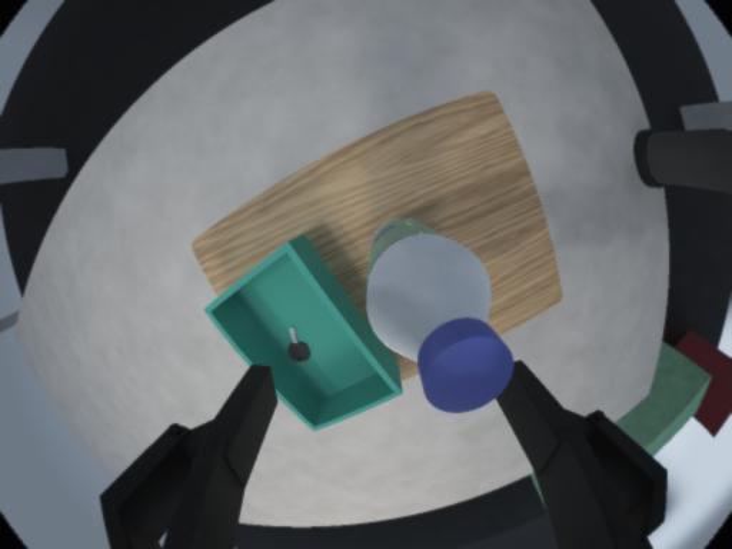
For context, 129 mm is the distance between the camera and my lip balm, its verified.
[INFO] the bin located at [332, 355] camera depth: 303 mm.
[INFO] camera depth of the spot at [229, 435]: 66 mm.
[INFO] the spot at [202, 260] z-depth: 278 mm.
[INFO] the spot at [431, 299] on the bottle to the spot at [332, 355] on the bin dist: 229 mm.
